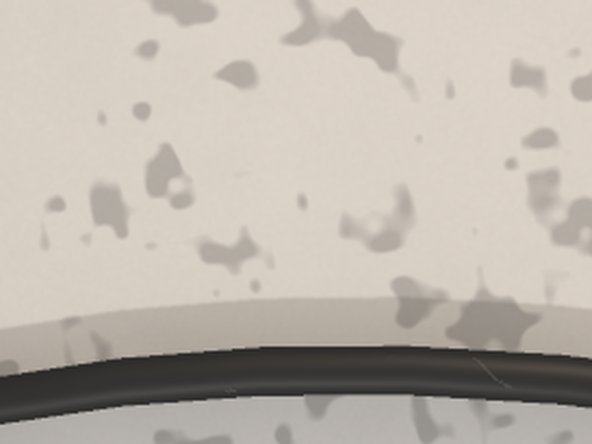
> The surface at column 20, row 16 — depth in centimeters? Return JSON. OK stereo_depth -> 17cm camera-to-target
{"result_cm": 17}
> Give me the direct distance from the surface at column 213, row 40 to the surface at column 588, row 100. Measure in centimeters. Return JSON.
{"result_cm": 6.1}
